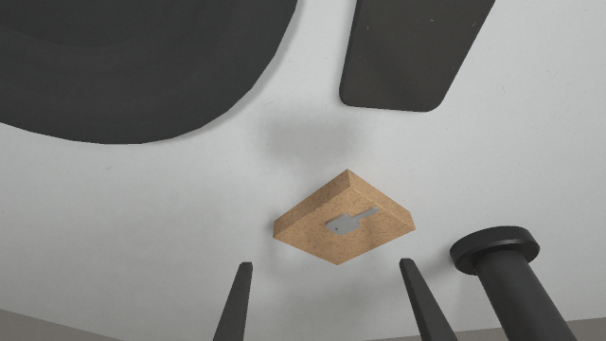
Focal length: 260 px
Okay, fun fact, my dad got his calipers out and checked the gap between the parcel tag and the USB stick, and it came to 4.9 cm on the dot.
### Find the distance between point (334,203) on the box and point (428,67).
12.4 cm.

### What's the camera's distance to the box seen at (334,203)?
22.5 cm.

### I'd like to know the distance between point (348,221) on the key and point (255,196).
9.3 cm.

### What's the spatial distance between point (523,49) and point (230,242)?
31.7 cm.

